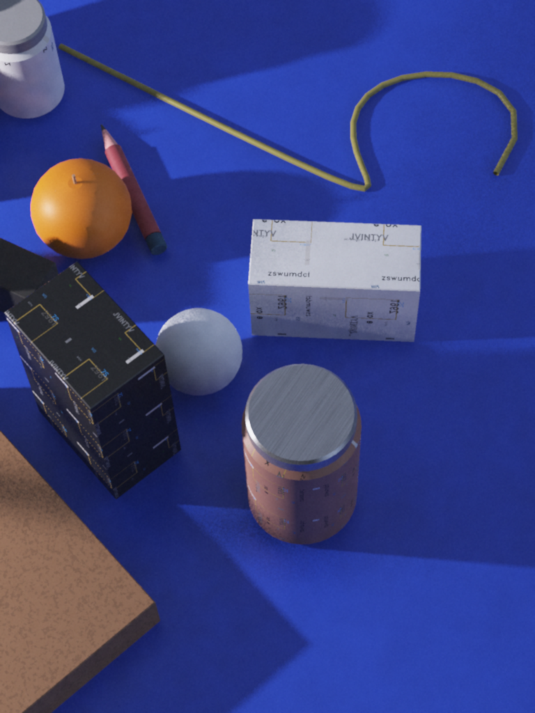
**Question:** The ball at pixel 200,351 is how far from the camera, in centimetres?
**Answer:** About 116.2cm from the camera.

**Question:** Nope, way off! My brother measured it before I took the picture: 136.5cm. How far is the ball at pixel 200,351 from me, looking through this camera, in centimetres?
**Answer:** Depth: 136.5cm.

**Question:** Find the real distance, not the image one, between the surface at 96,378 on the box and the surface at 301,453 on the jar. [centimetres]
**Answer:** Straight line: 17.2cm.

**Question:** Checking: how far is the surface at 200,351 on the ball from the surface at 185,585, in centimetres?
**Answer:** 20.3cm

